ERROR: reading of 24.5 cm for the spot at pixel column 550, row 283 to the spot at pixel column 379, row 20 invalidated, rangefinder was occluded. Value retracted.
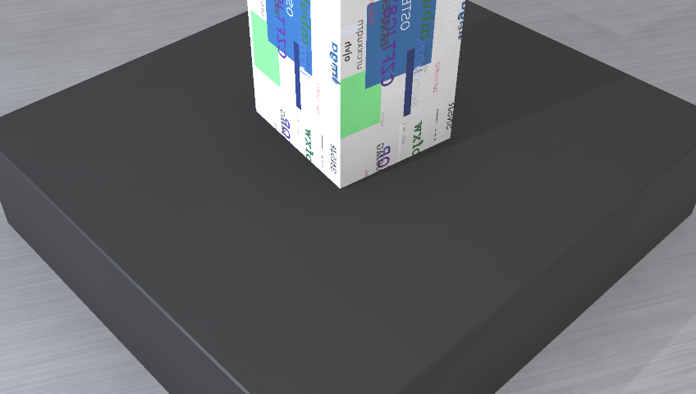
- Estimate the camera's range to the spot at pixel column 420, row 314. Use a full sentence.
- The z-distance from the camera to the spot at pixel column 420, row 314 is 29.5 cm.
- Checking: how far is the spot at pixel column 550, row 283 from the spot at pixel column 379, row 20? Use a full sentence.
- The vector from the spot at pixel column 550, row 283 to the spot at pixel column 379, row 20 has a length of 12 cm.
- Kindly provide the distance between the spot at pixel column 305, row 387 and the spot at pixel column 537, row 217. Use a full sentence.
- The spot at pixel column 305, row 387 and the spot at pixel column 537, row 217 are 12.2 cm apart.
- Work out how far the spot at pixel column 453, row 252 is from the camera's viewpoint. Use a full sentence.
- Measured from the camera, the spot at pixel column 453, row 252 is 31.8 cm away.
